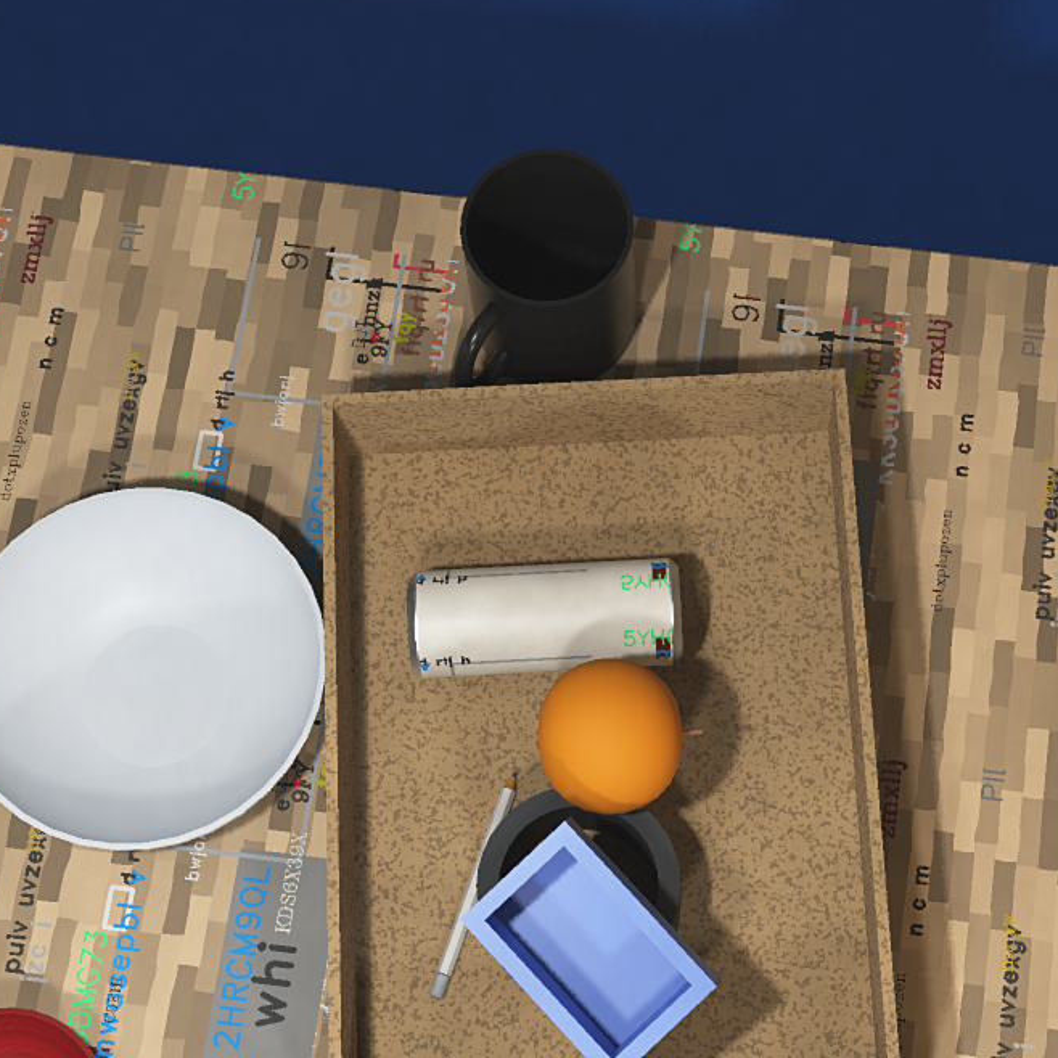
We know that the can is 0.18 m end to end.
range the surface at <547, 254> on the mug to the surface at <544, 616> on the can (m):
0.3
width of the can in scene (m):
0.07
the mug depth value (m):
2.17
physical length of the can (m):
0.18
